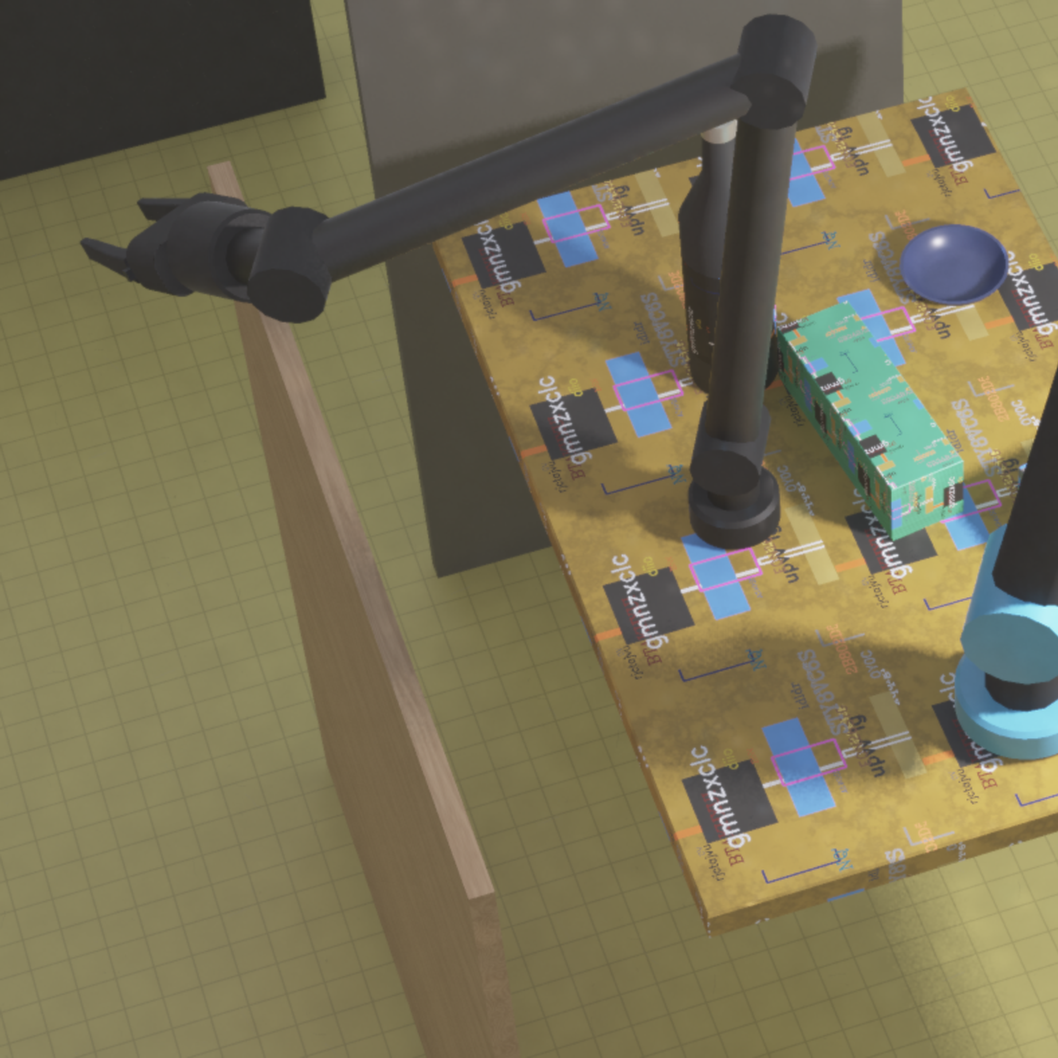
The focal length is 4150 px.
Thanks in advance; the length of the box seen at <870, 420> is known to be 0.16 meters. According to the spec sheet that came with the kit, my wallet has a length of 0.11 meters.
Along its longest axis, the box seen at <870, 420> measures 0.16 meters.
